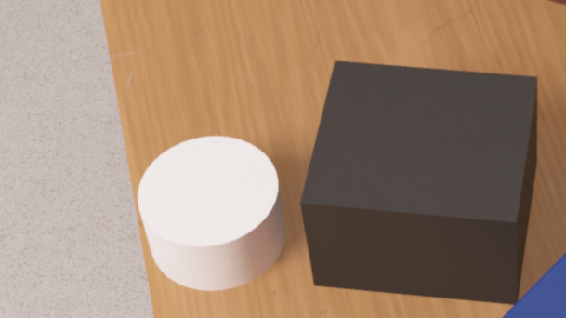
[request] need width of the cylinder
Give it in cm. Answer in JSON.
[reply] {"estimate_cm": 3.8}
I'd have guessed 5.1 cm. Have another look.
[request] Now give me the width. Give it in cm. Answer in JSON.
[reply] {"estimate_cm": 3.8}
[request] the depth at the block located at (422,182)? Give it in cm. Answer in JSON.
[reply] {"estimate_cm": 45.8}
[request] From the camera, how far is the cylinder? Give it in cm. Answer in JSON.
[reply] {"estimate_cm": 47.6}
